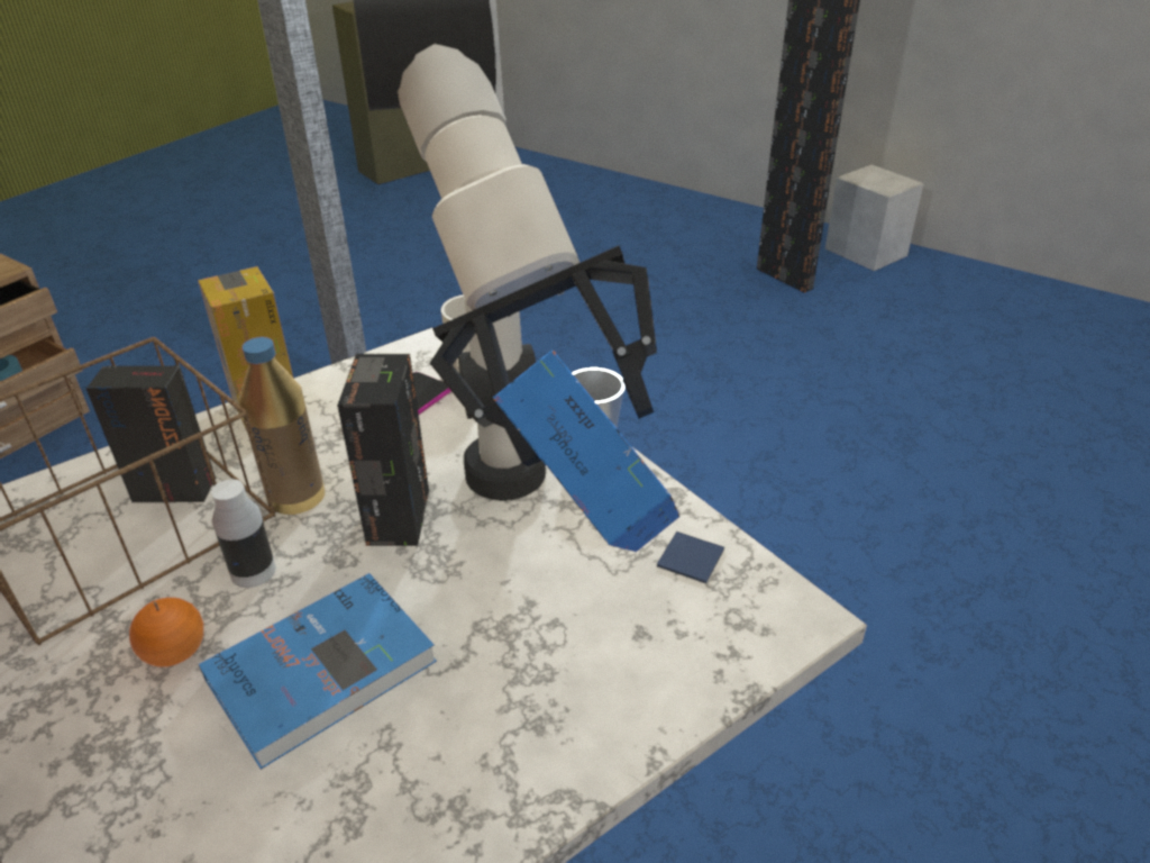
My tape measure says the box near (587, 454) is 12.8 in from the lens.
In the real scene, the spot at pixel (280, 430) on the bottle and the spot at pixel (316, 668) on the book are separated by 7.9 in, point to point.
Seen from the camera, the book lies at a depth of 24.9 in.
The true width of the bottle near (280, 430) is 1.7 in.
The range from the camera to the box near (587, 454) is 12.8 in.
